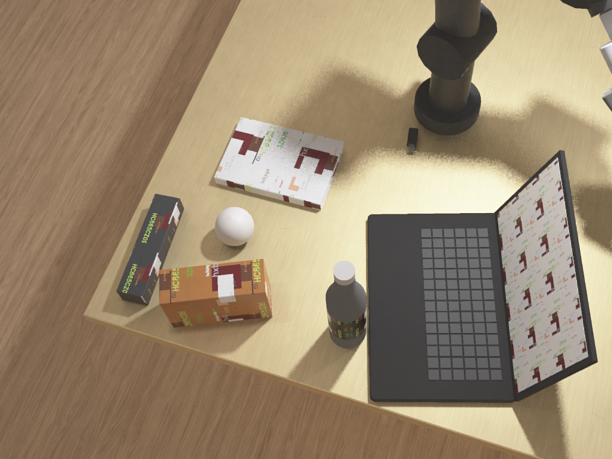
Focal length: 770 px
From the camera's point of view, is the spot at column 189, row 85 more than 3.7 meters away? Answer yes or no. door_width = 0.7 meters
No
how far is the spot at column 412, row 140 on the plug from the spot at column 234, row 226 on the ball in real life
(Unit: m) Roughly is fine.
0.4 meters
